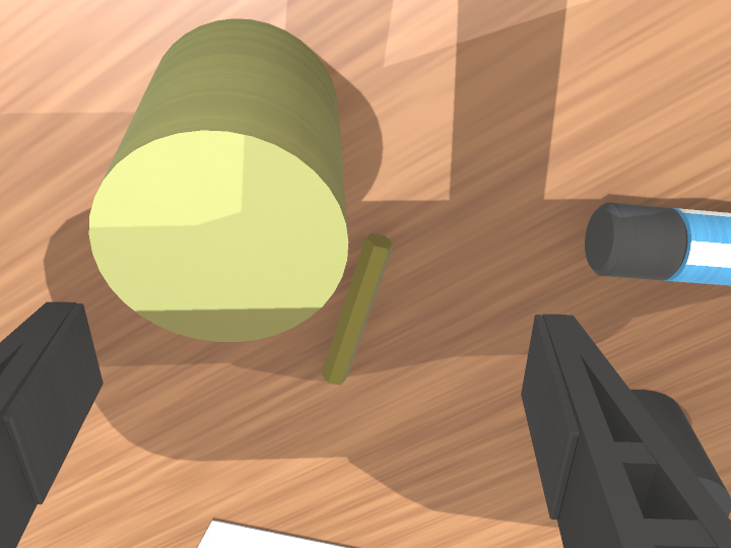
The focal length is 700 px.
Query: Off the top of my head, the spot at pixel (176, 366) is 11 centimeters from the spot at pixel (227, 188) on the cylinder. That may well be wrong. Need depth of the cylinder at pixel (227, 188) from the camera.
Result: The camera is 8 centimeters from the cylinder at pixel (227, 188).
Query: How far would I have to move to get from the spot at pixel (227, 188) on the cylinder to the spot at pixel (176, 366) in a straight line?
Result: roughly 7.9 centimeters
